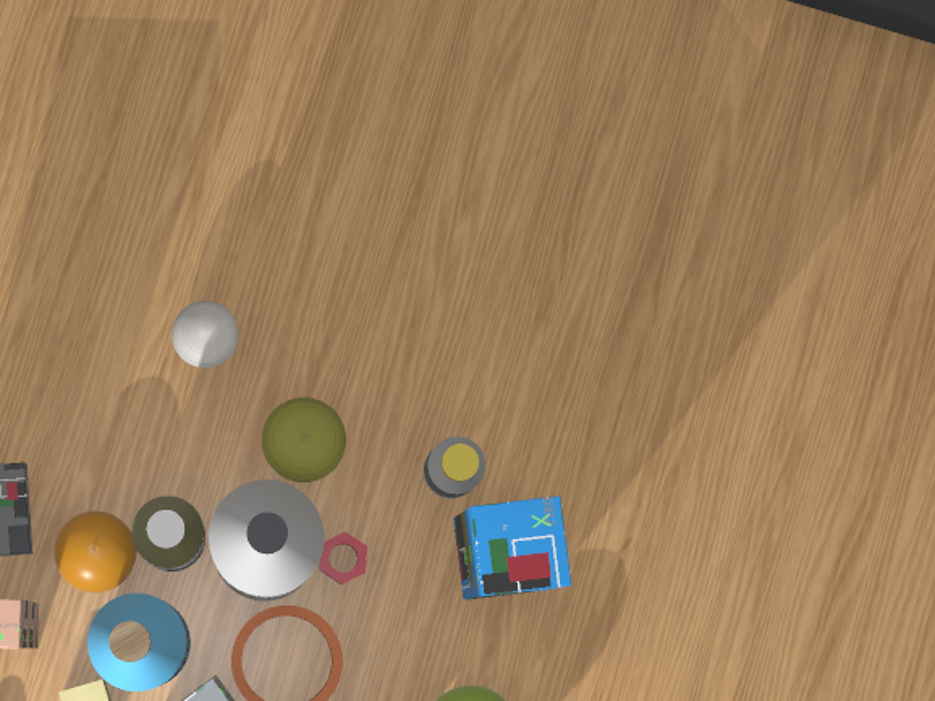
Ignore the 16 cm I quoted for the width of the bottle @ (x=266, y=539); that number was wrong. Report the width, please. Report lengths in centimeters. 9
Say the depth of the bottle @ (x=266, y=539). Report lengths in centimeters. 185
